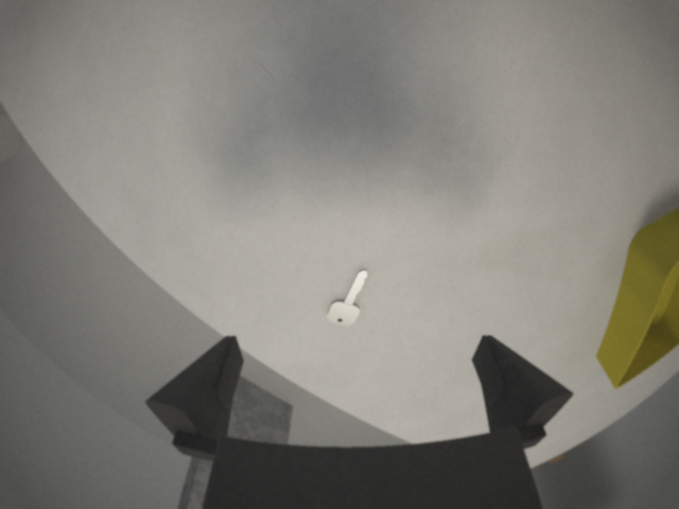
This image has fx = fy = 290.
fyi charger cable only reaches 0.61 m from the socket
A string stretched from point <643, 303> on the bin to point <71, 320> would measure 3.02 m.
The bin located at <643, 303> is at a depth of 0.159 m.
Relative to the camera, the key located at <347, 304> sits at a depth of 0.202 m.
